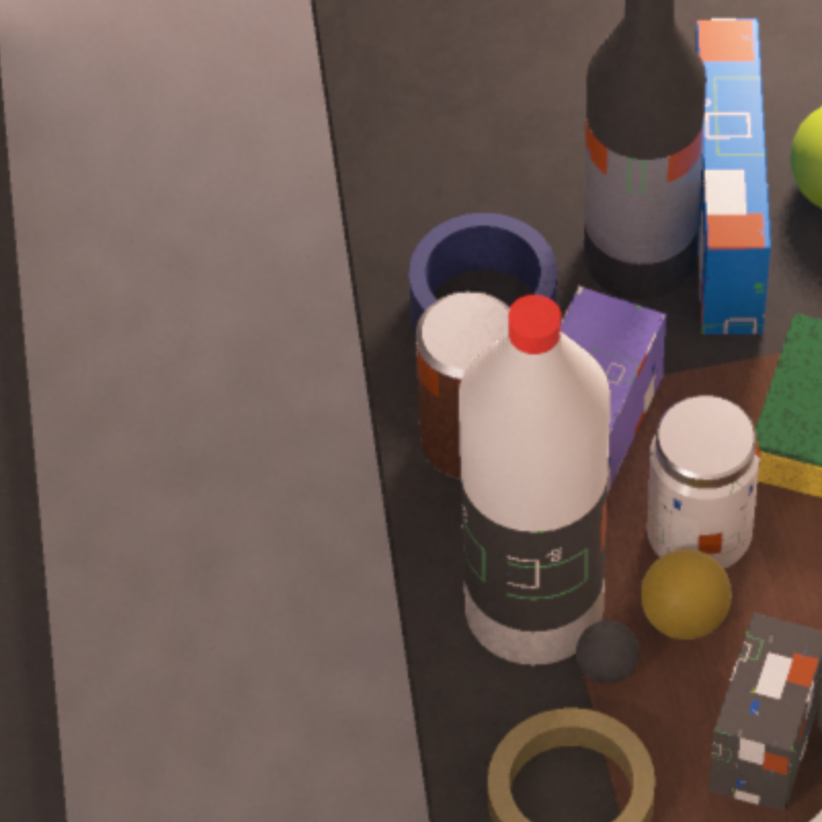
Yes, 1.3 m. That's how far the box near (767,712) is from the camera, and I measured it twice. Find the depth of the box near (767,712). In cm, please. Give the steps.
Distance from the camera ≈ 130.0 cm (given)
So the depth is 130.0 cm.
